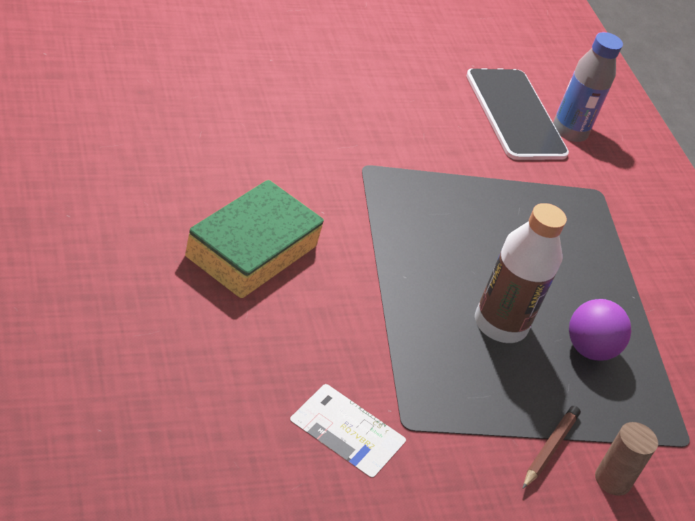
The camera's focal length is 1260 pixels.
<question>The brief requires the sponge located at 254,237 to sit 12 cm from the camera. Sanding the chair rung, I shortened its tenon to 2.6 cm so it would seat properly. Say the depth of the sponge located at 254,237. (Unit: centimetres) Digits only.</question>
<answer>114.1</answer>
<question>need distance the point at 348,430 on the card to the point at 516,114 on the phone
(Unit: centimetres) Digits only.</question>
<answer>51.2</answer>
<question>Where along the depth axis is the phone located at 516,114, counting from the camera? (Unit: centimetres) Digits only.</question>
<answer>141.6</answer>
